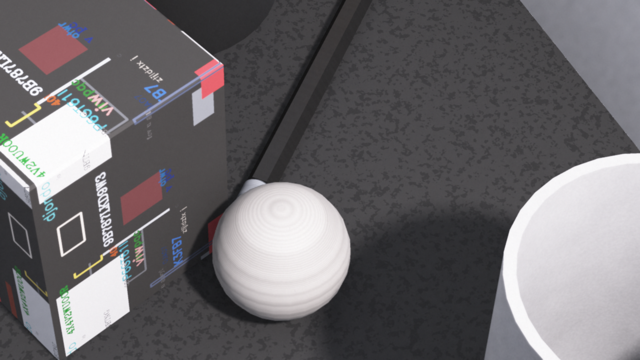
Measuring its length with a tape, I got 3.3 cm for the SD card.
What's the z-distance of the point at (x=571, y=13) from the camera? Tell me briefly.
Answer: About 54.4 cm from the camera.
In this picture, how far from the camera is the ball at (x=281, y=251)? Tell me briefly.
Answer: 46 cm from the camera.
